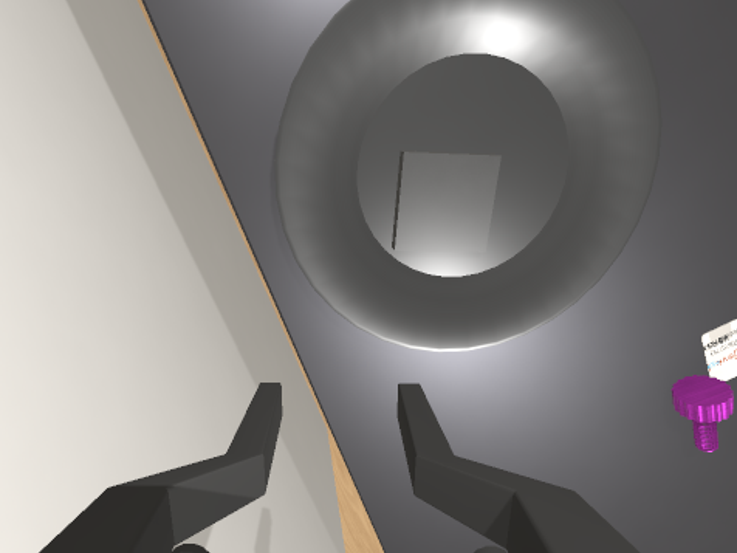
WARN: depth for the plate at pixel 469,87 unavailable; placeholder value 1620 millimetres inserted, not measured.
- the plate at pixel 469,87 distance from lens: 306 millimetres
